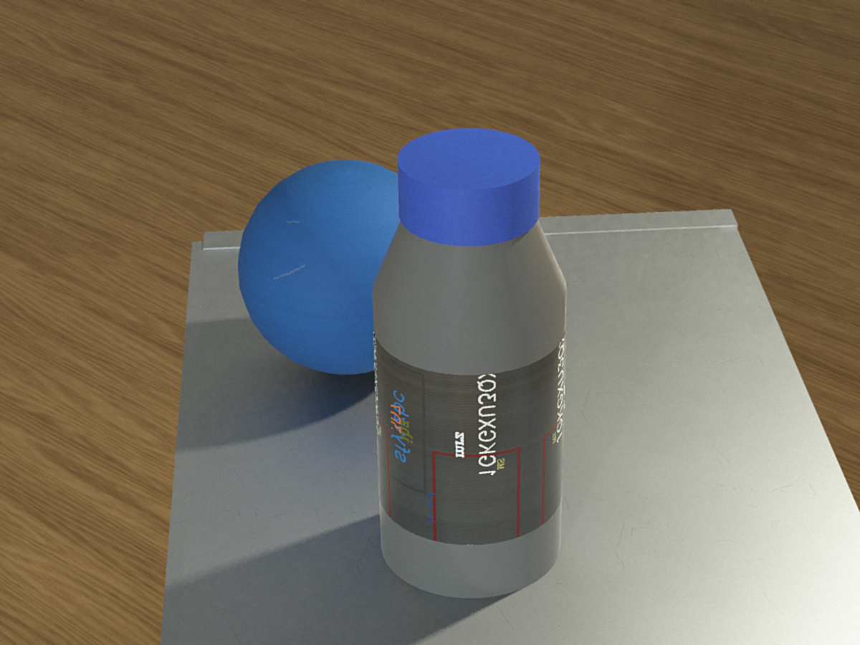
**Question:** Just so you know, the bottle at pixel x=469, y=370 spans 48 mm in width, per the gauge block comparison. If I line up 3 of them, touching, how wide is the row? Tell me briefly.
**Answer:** That comes to 144 mm.

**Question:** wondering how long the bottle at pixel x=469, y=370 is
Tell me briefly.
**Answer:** The span of the bottle at pixel x=469, y=370 along its longest direction is 122 mm.

